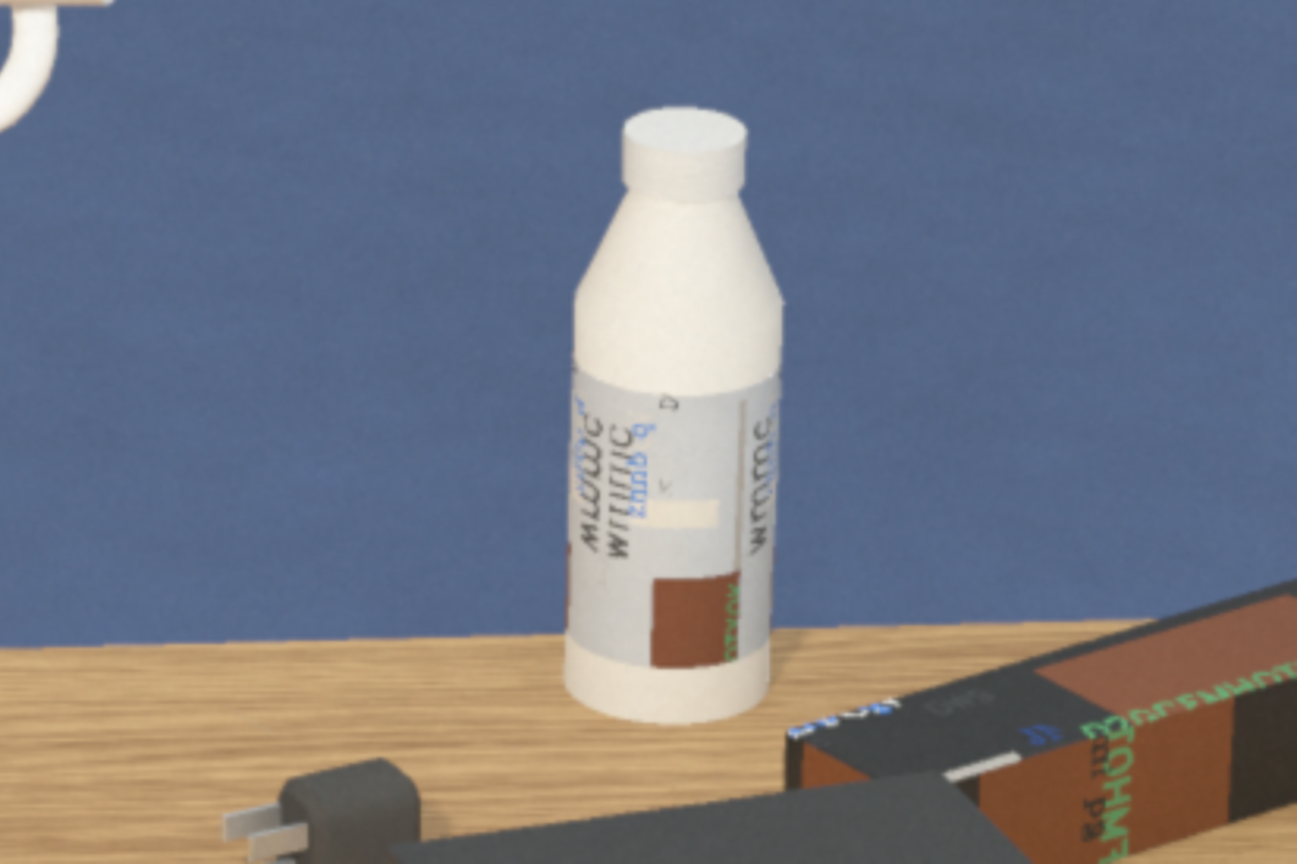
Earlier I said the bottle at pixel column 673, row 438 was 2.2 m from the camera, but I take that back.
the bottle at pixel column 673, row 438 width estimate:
0.05 m
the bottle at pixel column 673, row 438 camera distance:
2.8 m
